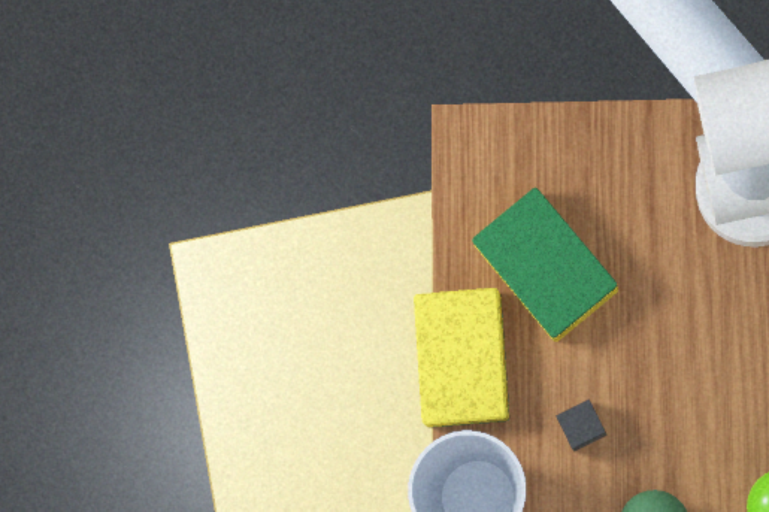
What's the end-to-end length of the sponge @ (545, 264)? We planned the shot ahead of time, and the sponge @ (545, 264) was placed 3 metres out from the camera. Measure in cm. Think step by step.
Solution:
Depth = 300.0 cm (your figure)
Opposite edges: (503, 214), (588, 316)
Size in pixels = √((588 - 503)² + (316 - 214)²) = 133 px
Focal length ≈ 2880 px
Actual size = depth · size in pixels / focal length = 300.0 · 133 / 2880 = 13.9 cm
